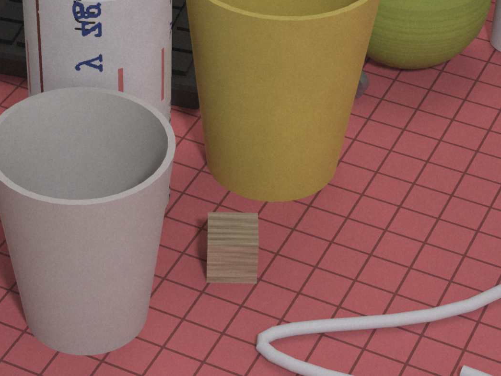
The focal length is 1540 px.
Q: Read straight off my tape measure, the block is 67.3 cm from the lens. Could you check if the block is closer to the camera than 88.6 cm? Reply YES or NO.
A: YES
